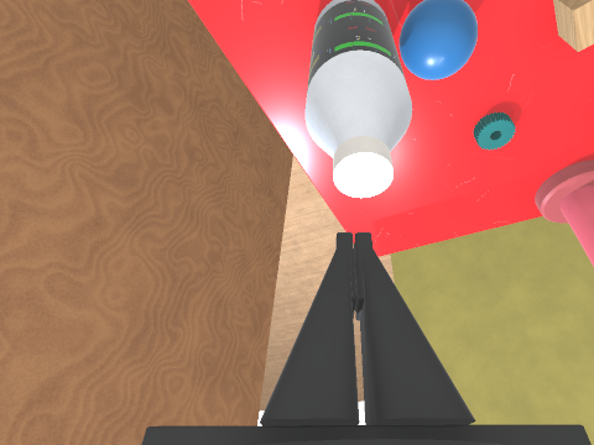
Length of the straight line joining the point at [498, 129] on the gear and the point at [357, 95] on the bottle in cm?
22 centimeters
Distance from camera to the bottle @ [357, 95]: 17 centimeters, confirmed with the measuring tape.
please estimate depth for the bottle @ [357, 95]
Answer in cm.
17 centimeters
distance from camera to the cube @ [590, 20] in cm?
21.7 centimeters
